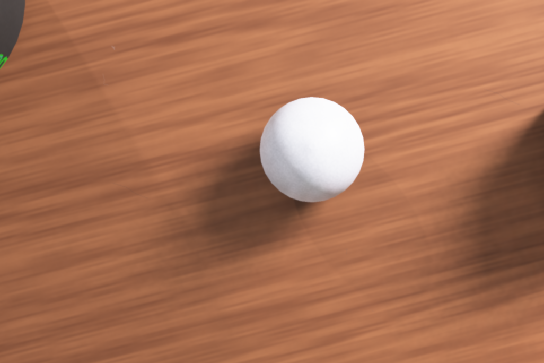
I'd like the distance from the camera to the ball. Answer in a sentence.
The depth is 13.2 inches.
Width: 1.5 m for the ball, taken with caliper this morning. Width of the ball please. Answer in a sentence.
It looks closer to 1.5 inches, so I'd double-check that 1.5 m.
